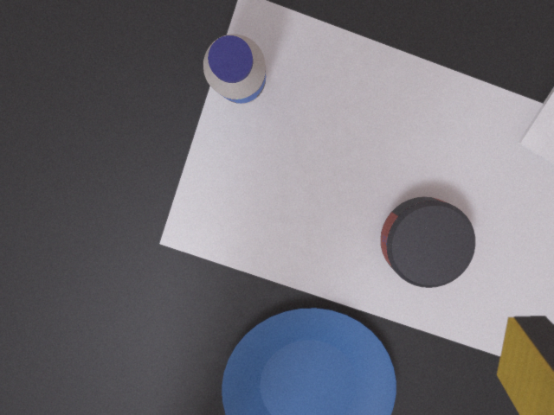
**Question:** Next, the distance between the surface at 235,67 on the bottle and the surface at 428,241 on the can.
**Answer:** approx 249 mm

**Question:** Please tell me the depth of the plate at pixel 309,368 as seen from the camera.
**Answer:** Around 516 mm.

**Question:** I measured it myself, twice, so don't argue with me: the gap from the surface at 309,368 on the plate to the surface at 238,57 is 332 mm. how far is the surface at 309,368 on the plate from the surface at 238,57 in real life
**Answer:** 332 mm

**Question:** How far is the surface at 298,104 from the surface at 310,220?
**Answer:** 115 mm

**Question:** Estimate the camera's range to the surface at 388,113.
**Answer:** Depth: 479 mm.

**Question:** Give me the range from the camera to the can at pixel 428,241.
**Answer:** 464 mm.

